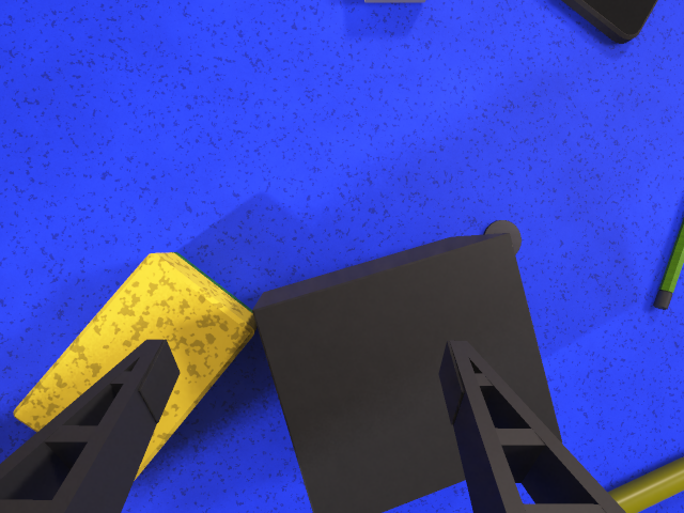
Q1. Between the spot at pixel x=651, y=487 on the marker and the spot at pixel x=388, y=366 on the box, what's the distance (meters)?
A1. Roughly 0.217 meters.

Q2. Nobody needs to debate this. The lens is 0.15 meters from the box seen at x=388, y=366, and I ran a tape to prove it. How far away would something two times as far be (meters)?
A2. 0.3 meters.

